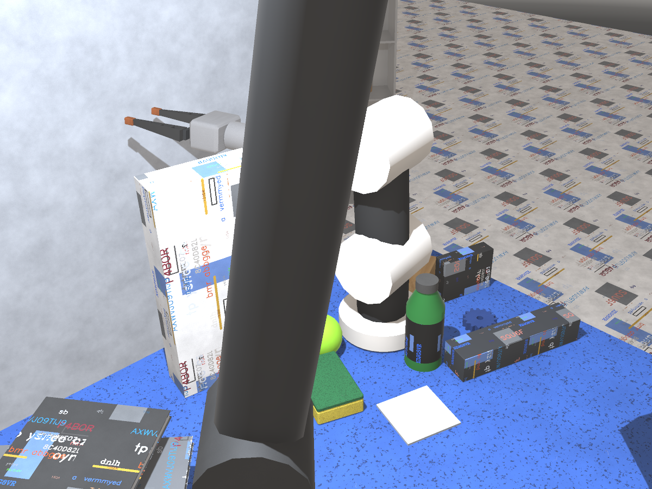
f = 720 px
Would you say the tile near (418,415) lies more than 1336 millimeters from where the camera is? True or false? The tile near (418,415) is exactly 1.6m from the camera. True
